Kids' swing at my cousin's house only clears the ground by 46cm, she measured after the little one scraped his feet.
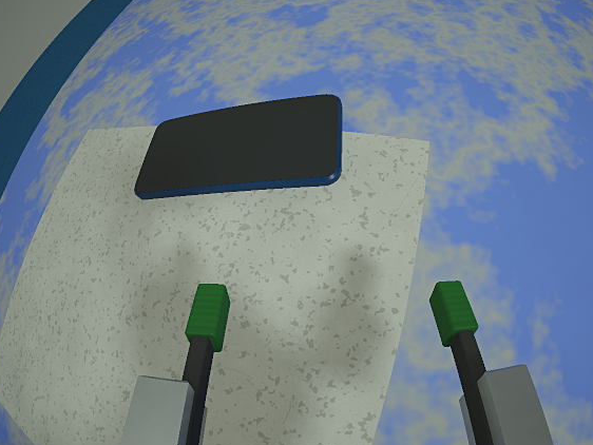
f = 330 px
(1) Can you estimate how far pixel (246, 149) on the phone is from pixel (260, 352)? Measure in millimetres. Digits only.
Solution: 130
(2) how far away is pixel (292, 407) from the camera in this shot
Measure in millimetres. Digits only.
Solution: 145
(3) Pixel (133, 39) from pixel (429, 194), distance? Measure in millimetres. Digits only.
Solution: 467
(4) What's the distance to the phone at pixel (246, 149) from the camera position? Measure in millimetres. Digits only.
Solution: 213
